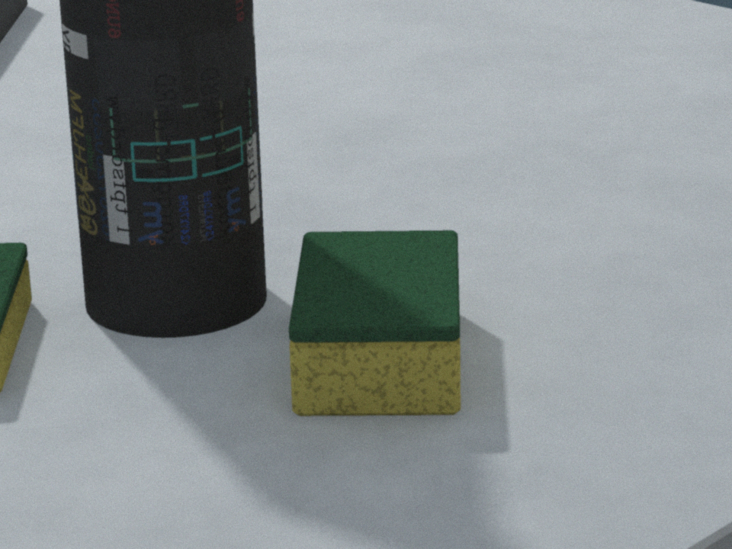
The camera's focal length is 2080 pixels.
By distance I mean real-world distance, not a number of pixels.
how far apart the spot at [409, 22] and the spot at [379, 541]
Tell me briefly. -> Approximately 611 millimeters.
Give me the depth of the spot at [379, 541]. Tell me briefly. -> Looks like 685 millimeters.
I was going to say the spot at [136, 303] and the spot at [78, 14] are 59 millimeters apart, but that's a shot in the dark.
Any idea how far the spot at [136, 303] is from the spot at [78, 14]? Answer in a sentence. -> The distance is about 119 millimeters.
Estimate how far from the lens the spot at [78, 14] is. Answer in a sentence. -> That's 797 millimeters.
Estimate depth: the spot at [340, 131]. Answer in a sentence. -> I'd say 1066 millimeters.
